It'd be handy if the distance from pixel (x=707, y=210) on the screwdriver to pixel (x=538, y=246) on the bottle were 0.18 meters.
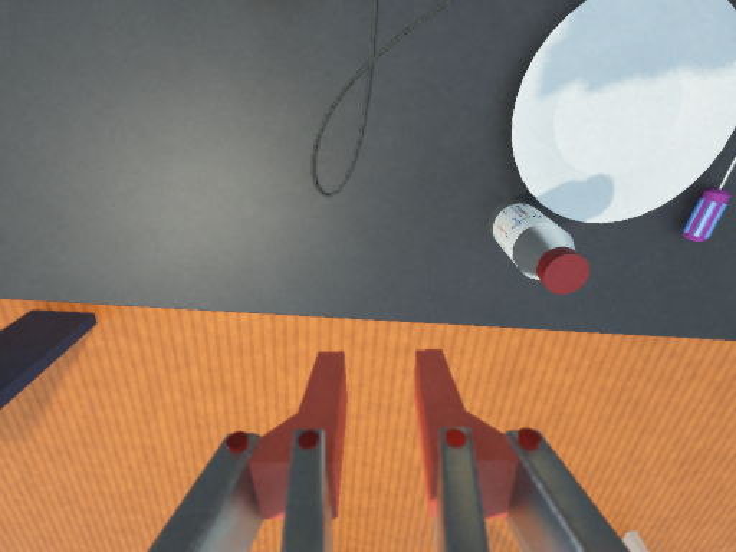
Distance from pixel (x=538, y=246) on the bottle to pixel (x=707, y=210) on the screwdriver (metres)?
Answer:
about 0.19 meters
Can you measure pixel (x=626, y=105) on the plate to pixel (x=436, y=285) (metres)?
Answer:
about 0.22 meters
